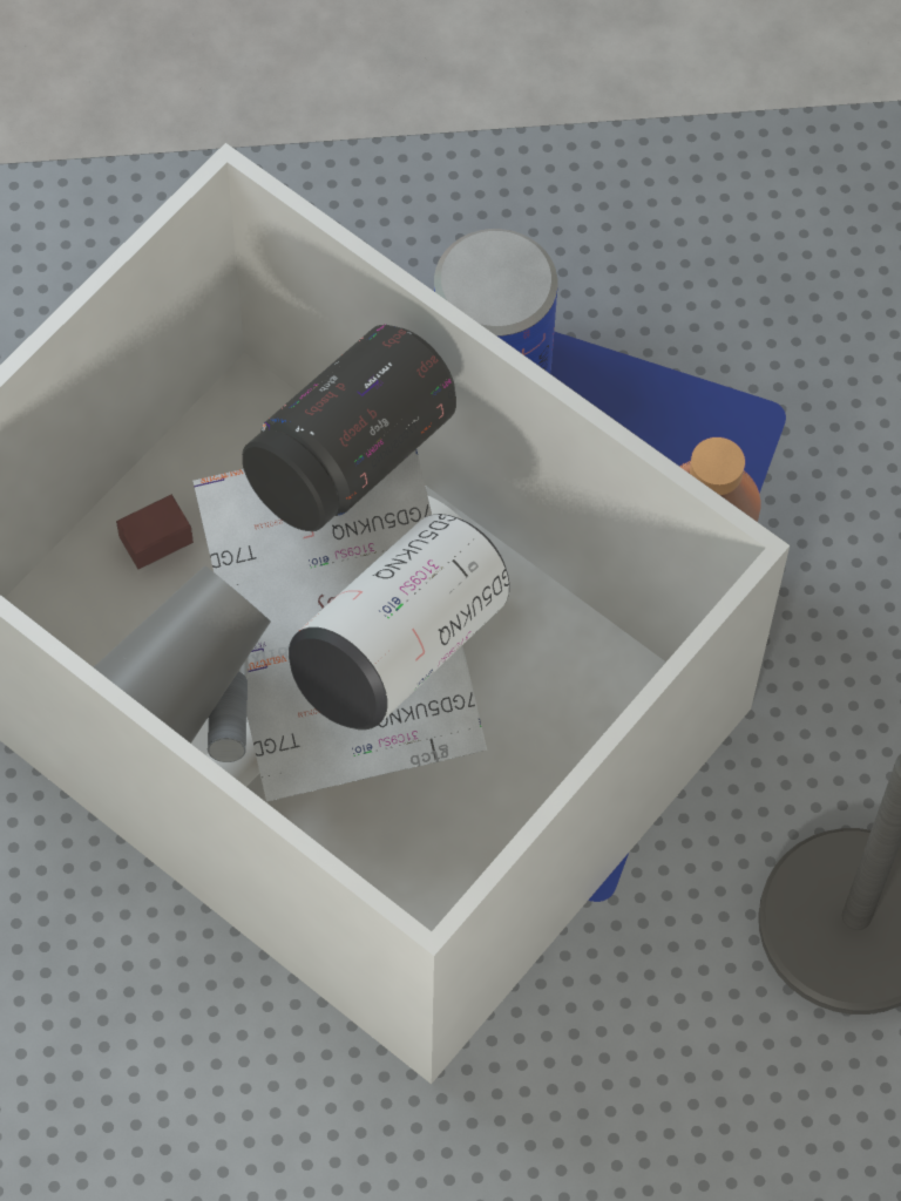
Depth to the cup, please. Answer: around 5.7 ft
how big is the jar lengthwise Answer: around 0.4 ft
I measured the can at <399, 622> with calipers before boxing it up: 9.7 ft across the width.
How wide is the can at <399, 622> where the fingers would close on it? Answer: It looks closer to 0.2 ft, so I'd double-check that 9.7 ft.
